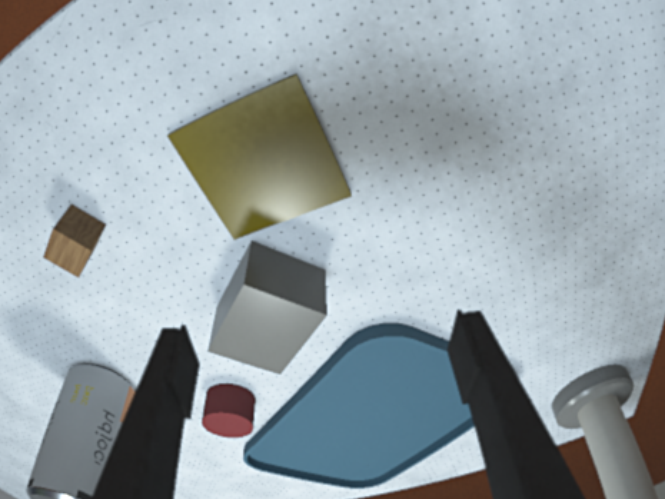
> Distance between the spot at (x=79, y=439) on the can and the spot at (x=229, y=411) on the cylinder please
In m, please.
0.119
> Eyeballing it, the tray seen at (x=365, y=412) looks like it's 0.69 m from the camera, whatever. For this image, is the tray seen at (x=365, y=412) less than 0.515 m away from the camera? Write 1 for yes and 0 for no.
1
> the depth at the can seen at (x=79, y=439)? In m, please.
0.263
